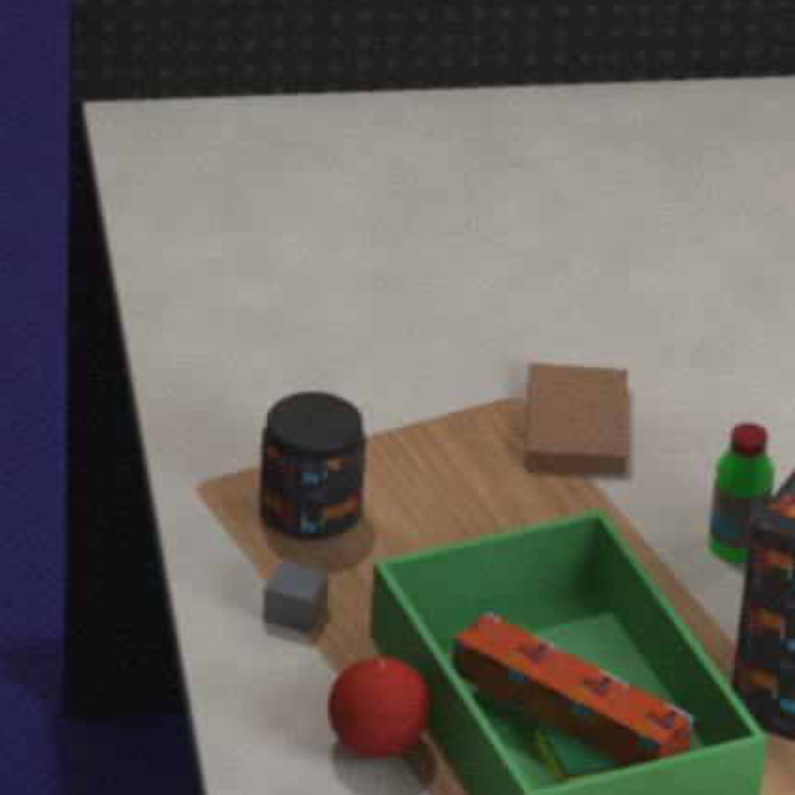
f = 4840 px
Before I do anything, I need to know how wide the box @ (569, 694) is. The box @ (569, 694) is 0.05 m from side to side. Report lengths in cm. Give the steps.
True size = 5.0 cm, as given
So the width is 5.0 cm.
